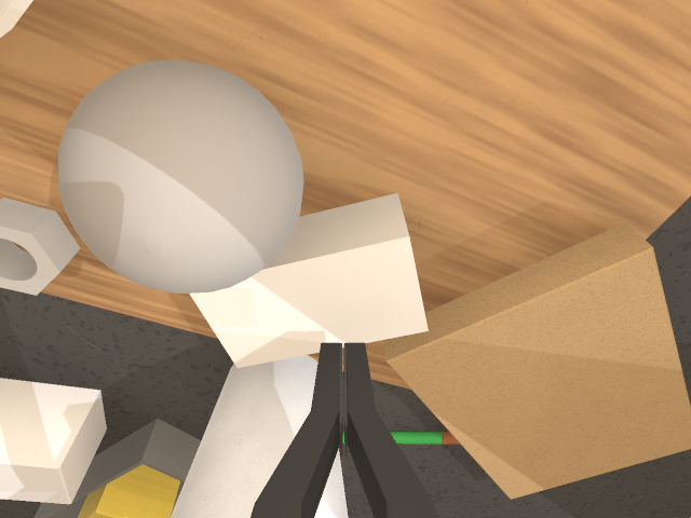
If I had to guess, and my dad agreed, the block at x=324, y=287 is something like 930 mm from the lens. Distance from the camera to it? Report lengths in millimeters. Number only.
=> 153
